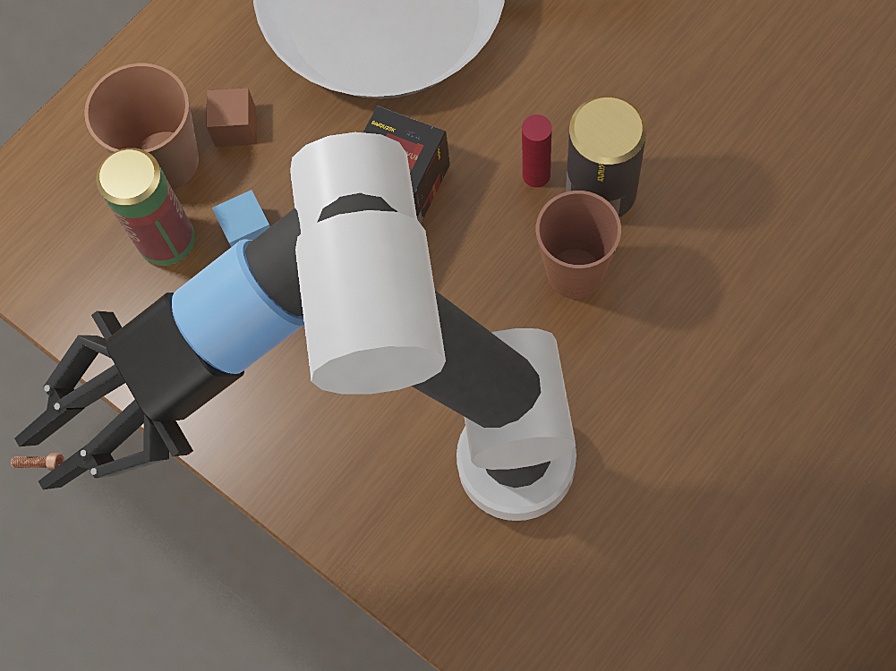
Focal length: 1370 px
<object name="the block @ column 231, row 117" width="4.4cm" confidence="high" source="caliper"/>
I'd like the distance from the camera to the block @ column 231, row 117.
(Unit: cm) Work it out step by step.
Actual size = 4.4 cm (from the question)
Edge pixels: (207, 117), (255, 117)
Size in the image = 255 - 207 = 48 px
Distance = focal length * actual size / size in the image = 1370 * 4.4 / 48 = 125.6 cm
